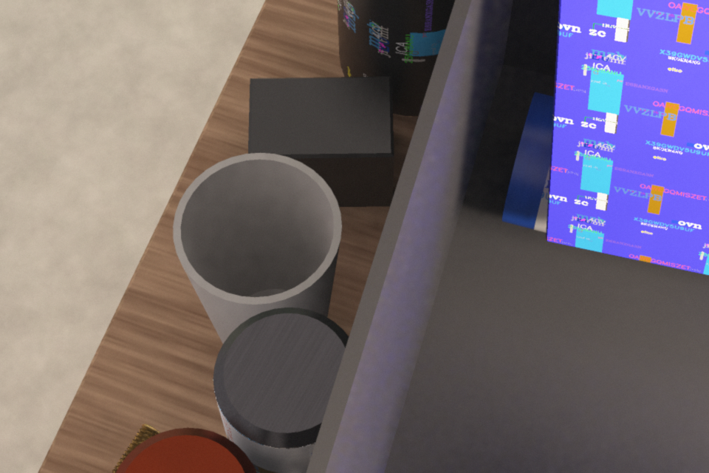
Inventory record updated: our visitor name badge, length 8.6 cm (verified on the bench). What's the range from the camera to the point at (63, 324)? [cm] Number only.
152.8

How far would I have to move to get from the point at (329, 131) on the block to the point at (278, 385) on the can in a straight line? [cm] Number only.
17.3

